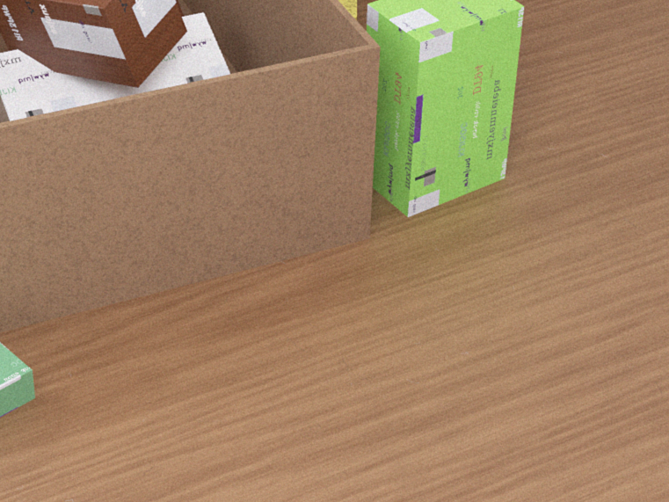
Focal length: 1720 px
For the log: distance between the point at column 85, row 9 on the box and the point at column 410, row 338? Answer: 0.327 metres
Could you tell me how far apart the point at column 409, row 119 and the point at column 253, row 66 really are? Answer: 0.212 metres
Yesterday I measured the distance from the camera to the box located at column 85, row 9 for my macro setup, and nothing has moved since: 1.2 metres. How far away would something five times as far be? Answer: 6 metres
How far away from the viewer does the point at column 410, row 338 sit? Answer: 1.214 metres
